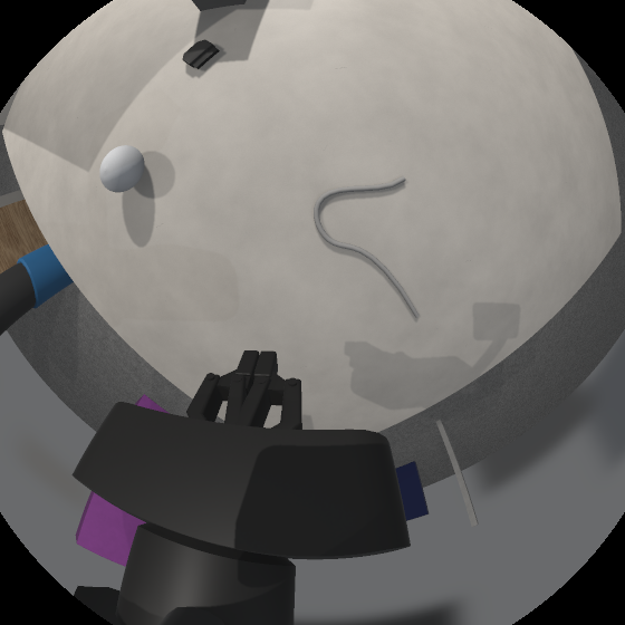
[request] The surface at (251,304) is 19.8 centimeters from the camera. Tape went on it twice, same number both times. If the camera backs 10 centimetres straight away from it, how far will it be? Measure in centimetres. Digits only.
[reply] 29.8
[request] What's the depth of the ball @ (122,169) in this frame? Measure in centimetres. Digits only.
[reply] 10.3
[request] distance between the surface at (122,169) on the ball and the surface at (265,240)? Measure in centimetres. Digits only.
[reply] 13.1
